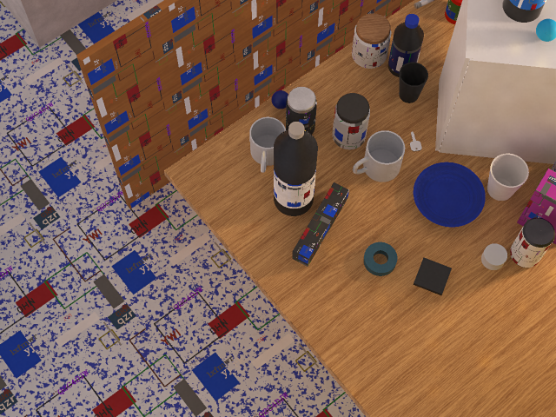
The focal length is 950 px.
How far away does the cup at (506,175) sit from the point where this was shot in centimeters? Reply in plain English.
In camera coordinates, the cup at (506,175) has a depth of 209 centimeters.

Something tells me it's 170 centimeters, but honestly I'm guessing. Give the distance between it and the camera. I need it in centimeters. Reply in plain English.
The depth of the cup at (506,175) is 209 centimeters.

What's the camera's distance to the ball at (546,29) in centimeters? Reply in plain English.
Relative to the camera, the ball at (546,29) sits at a depth of 178 centimeters.

